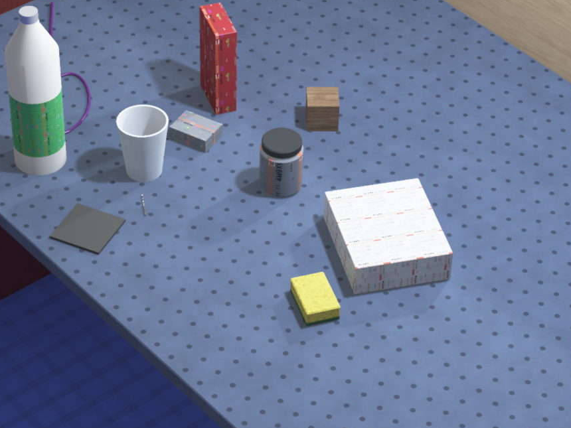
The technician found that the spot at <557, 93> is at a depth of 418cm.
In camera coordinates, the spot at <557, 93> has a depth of 418cm.
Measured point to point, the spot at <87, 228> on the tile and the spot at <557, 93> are 112cm apart.
